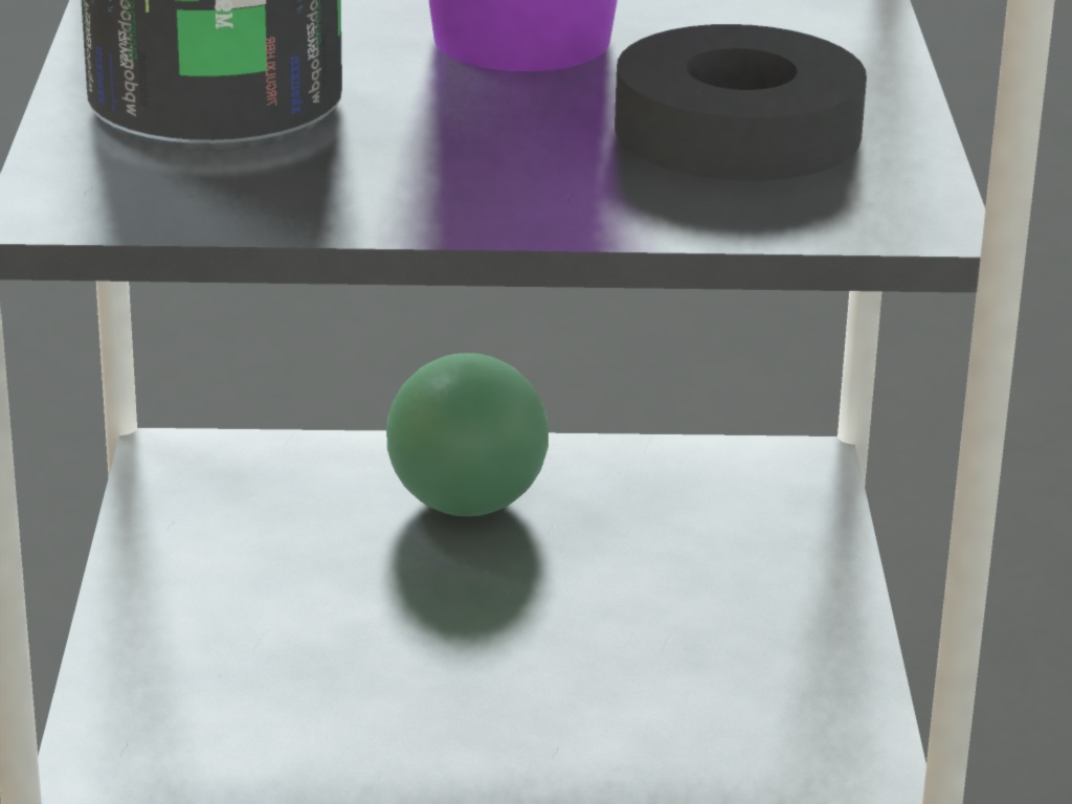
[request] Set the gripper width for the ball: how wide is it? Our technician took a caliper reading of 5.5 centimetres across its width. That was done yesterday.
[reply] 5.5 centimetres
